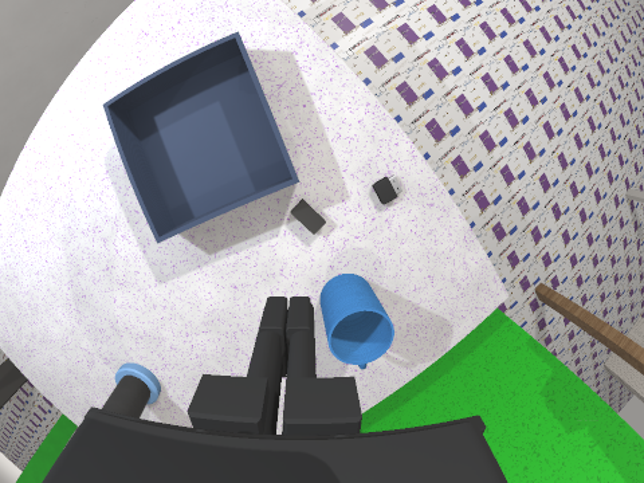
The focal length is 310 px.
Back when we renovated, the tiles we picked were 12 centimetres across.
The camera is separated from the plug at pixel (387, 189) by 39.9 centimetres.
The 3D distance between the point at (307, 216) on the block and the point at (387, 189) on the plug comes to 11.1 centimetres.
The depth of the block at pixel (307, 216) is 39.3 centimetres.
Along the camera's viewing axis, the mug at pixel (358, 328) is 42.8 centimetres out.
